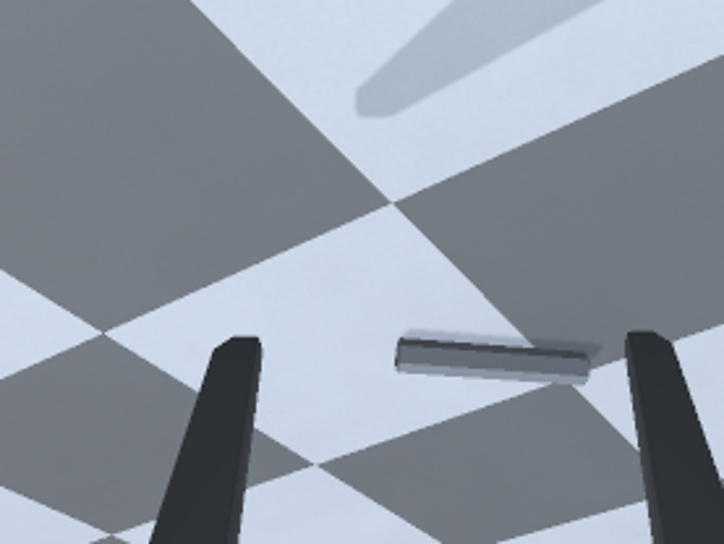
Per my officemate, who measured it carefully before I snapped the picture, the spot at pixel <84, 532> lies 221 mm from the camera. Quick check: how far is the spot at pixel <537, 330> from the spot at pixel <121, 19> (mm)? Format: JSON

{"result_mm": 85}

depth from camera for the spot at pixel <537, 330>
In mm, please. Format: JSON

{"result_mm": 157}

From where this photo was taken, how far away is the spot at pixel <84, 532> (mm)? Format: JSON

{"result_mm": 221}

